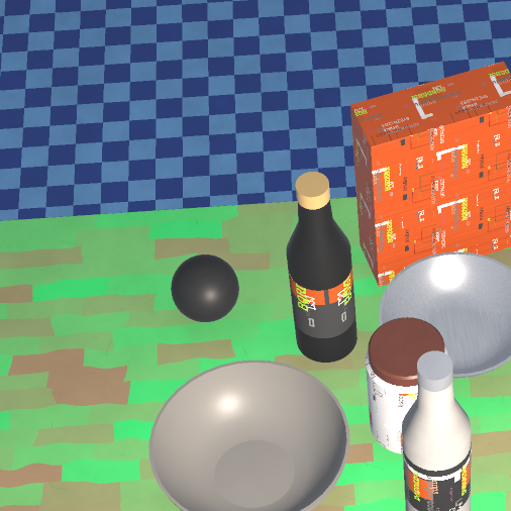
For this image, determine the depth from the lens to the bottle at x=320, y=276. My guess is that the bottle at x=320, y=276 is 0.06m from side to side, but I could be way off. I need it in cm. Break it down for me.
True span ≈ 5.9 cm
Edge pixels: (288, 270), (351, 263)
Span in the image = √((351 - 288)² + (270 - 263)²) = 63 px
Focal length ≈ 2010 px
Distance from the camera = focal length × true span / span in the image = 2010 × 5.9 / 63 = 188.2 cm
